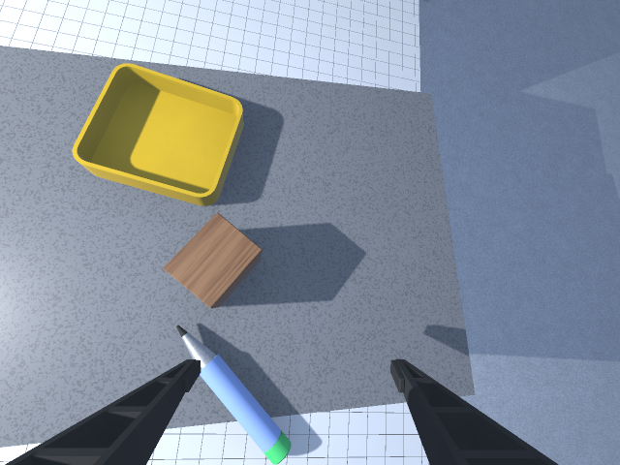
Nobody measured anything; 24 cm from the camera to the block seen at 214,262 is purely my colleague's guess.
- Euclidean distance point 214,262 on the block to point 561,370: 163 cm
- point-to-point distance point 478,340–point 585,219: 88 cm
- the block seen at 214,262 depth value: 20 cm
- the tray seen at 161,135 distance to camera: 27 cm
